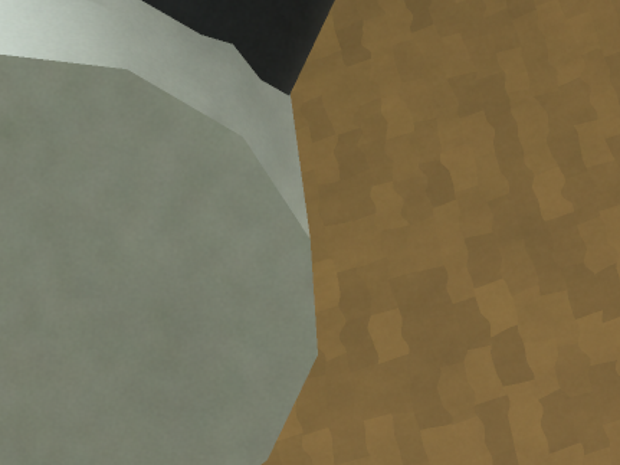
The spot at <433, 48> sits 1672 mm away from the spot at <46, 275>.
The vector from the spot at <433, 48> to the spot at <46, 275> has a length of 1672 mm.
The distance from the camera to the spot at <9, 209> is 442 mm.
